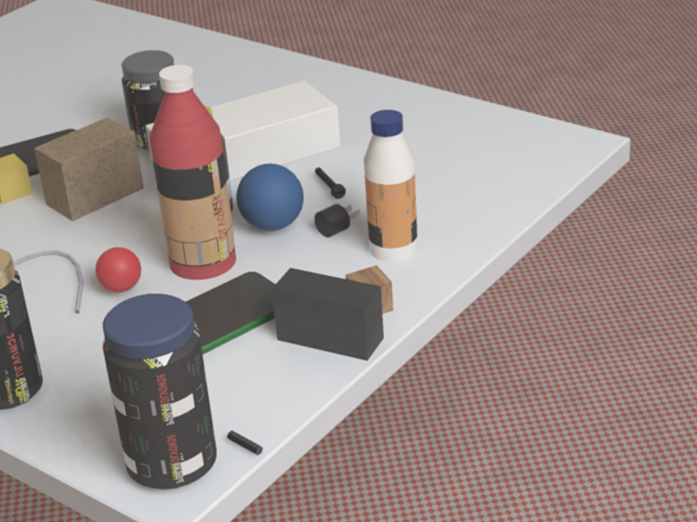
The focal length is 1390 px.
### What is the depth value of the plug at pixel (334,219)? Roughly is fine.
1.36 m.

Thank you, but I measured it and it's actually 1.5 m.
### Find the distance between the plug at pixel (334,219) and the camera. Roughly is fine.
1.5 m.

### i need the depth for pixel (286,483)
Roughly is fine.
2.35 m.

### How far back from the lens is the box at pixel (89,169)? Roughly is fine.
1.57 m.

